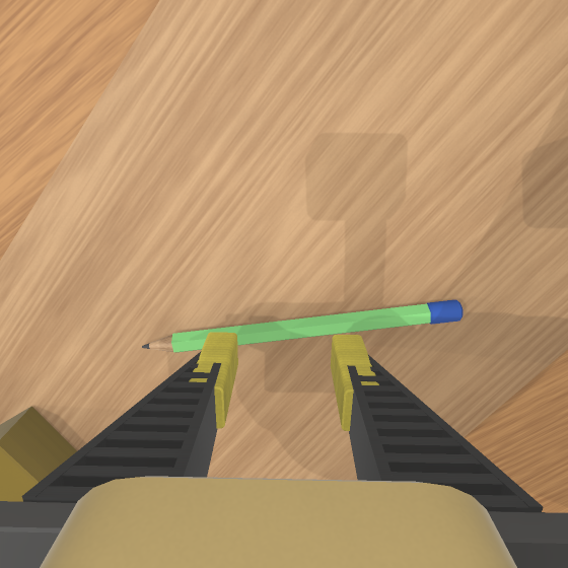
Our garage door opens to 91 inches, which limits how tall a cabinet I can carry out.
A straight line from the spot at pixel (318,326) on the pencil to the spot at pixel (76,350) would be 4.2 inches long.
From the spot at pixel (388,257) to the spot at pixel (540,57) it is 3.4 inches.
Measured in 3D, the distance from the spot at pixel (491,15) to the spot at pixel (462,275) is 3.7 inches.
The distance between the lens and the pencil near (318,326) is 6.3 inches.
